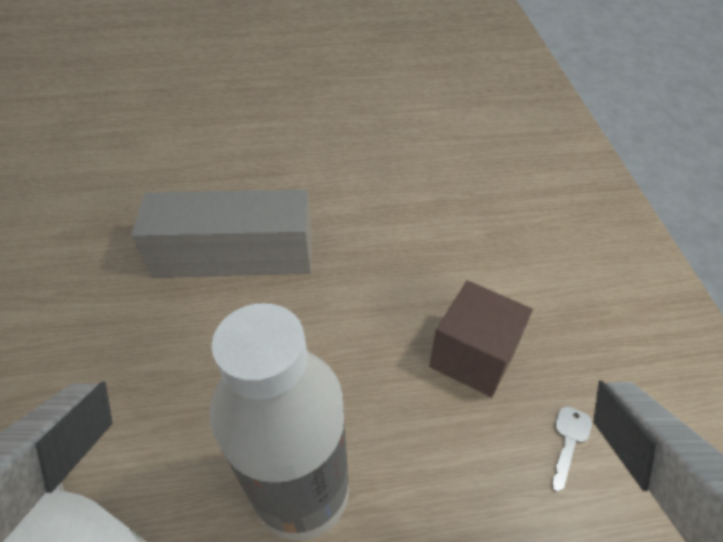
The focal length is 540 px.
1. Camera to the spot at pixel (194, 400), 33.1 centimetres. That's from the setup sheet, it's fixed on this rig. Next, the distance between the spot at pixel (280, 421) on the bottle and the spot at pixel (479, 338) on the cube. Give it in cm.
15.3 centimetres
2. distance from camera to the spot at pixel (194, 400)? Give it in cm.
33.1 centimetres
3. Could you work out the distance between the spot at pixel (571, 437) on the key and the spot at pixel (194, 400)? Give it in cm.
22.7 centimetres
